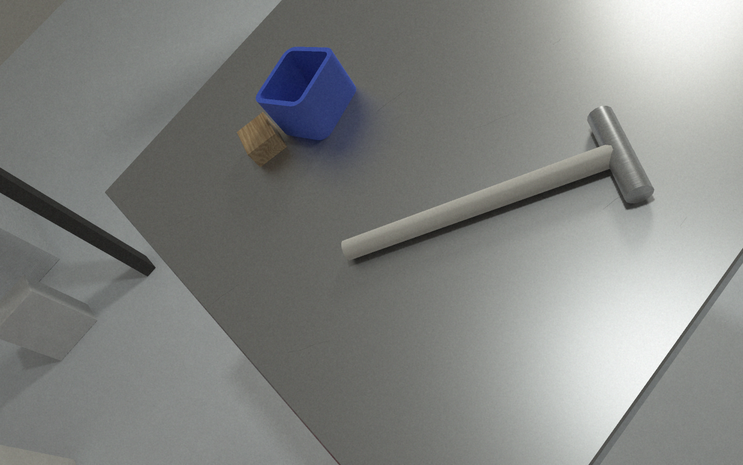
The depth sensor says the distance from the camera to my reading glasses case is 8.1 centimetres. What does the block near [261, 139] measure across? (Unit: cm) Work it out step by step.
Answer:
Distance: about 79.4 cm
Endpoints: (246, 151), (276, 128)
Size in the image = sqrt((276 - 246)^2 + (151 - 128)^2) = 38 px
Focal length: about 540 px
Physical size = distance * size in the image / focal length = 79.4 * 38 / 540 = 5.6 cm
